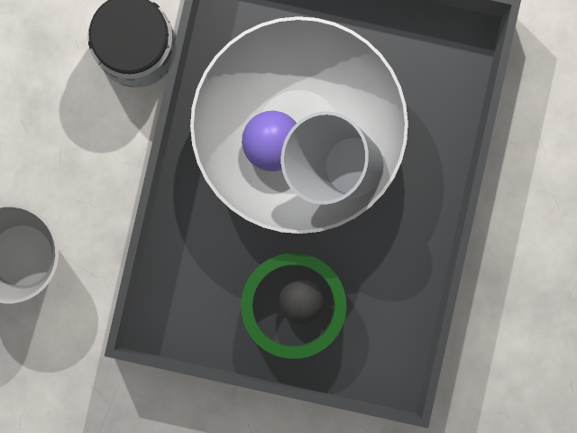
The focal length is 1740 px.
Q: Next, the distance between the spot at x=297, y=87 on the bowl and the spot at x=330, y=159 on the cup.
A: approx. 0.08m
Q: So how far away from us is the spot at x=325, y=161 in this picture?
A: approx. 1.62m
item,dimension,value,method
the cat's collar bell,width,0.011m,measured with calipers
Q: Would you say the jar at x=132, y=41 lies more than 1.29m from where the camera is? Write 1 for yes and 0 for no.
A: 1
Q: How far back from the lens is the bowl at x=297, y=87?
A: approx. 1.65m
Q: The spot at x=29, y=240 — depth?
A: approx. 1.65m
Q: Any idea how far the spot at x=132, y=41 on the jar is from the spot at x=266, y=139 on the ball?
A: approx. 0.15m
